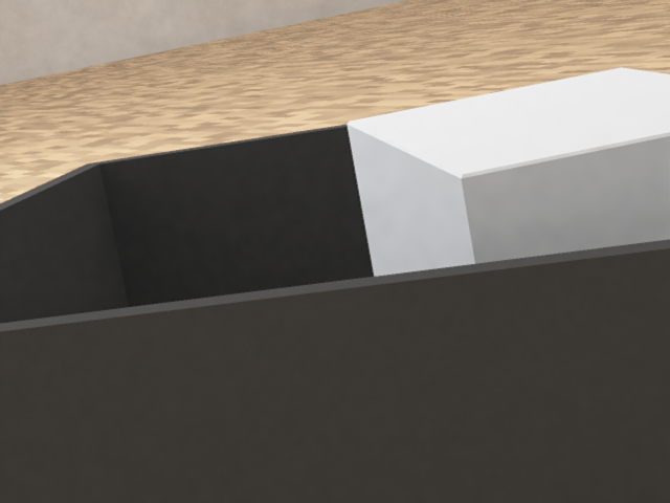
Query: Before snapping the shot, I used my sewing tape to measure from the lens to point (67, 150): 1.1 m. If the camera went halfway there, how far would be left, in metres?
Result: 0.55 m
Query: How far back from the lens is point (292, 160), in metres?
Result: around 0.46 m
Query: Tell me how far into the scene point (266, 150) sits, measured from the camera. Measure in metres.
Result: around 0.461 m
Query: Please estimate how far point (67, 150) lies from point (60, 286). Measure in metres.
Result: around 0.675 m
